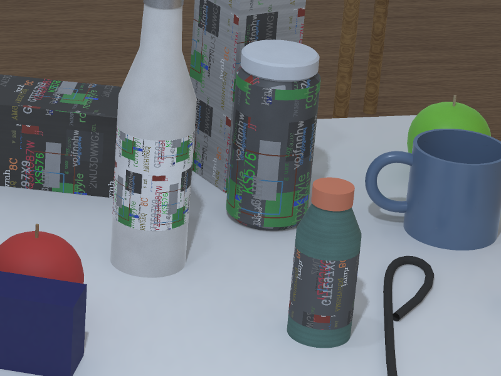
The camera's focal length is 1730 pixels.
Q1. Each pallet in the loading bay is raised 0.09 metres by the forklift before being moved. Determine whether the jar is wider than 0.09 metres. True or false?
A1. False

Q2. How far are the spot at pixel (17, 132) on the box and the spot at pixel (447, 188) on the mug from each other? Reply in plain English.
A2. Roughly 0.36 metres in a straight line.

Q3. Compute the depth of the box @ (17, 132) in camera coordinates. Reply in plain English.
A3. Estimated at 1.47 metres.

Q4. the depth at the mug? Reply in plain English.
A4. Roughly 1.41 metres from the viewpoint.

